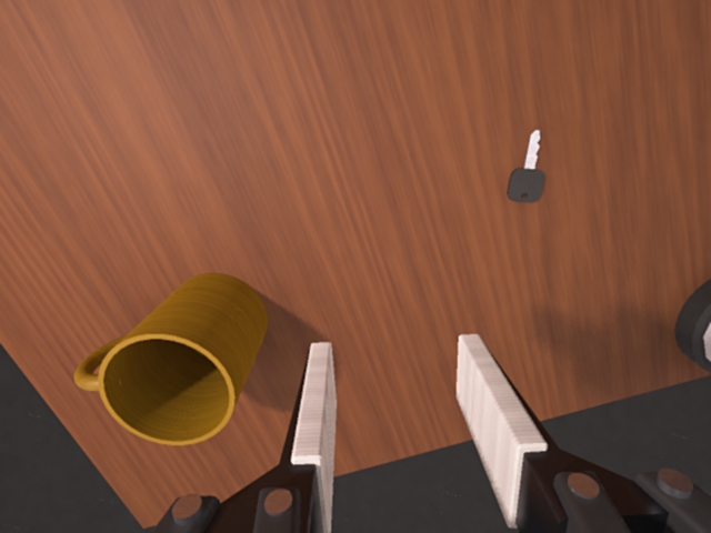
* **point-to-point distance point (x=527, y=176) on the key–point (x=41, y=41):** 32.7 centimetres
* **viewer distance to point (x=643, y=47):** 24.6 centimetres
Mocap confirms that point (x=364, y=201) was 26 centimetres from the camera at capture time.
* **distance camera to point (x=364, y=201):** 26 centimetres
